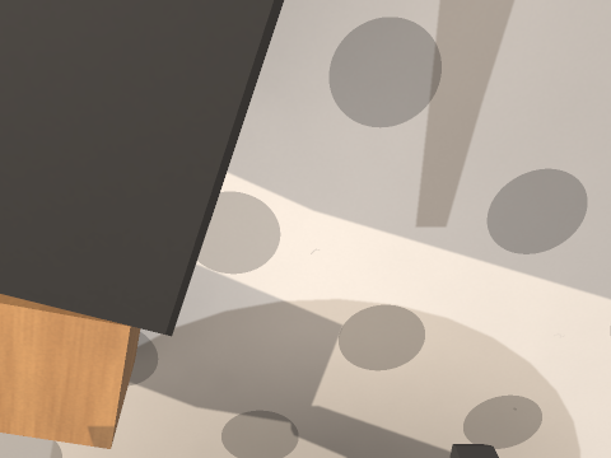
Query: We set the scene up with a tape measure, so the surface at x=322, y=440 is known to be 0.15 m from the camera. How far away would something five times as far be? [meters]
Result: 0.75 m
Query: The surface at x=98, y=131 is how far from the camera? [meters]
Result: about 0.043 m
